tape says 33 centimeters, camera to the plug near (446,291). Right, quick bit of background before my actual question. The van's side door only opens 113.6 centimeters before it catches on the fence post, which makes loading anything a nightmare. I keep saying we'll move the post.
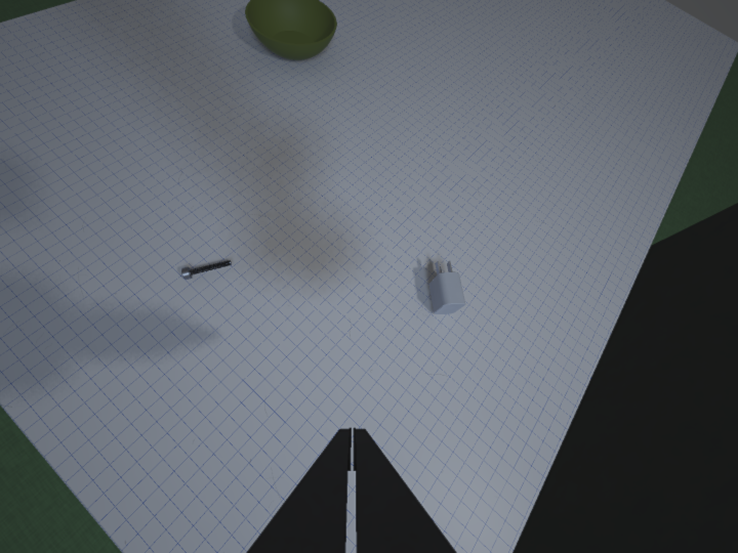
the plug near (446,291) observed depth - 33 centimeters
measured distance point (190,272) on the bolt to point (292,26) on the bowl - 45.2 centimeters
